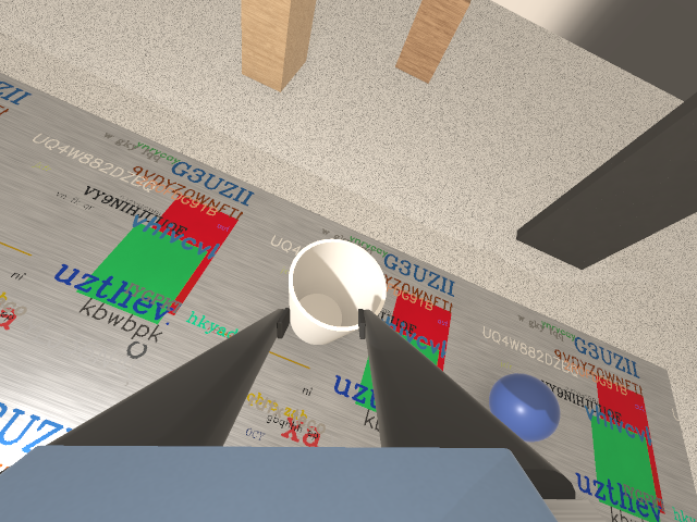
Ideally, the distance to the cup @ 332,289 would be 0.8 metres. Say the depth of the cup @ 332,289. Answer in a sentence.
The distance from the camera to the cup @ 332,289 is 0.308 metres.
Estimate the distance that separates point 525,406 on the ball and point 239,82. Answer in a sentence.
The distance from point 525,406 on the ball to point 239,82 is 1.95 metres.
